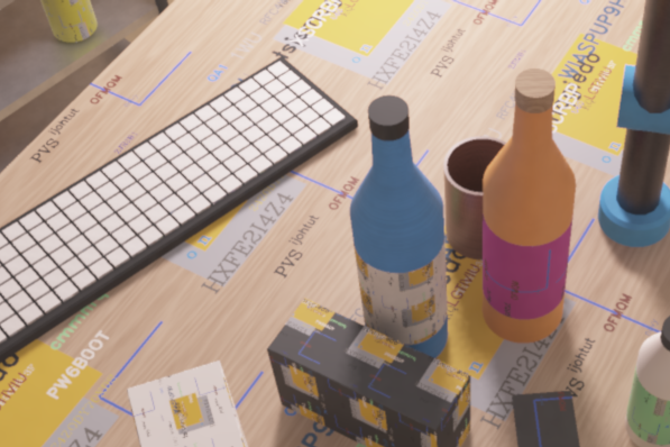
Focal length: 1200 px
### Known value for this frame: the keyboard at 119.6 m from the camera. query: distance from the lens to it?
119.6 m can't be right. It looks like about 119.6 cm.

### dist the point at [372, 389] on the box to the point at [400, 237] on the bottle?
Straight line: 12.9 cm.

